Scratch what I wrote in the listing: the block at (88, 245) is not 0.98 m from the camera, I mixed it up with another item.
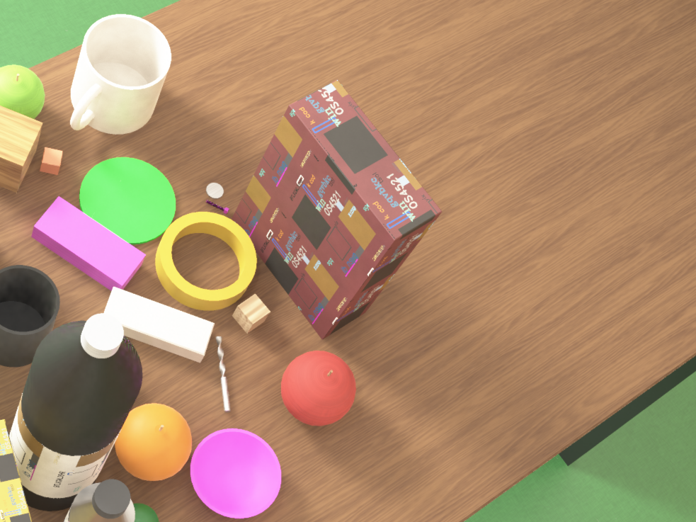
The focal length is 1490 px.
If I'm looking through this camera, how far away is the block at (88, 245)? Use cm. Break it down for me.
Actual size ≈ 4.8 cm
Edges: (74, 265), (101, 225)
Size in pixels = √((101 - 74)² + (265 - 225)²) = 48 px
Depth = focal length × actual size / size in pixels = 1490 × 4.8 / 48 = 149.0 cm
